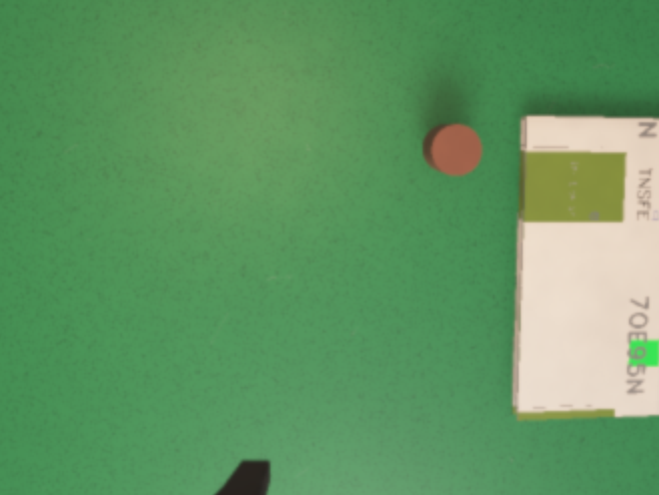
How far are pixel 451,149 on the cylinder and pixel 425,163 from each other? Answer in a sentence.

The 3D distance between pixel 451,149 on the cylinder and pixel 425,163 comes to 32 mm.

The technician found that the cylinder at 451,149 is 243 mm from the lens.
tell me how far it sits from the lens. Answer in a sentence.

The z-distance from the camera to the cylinder at 451,149 is 243 mm.

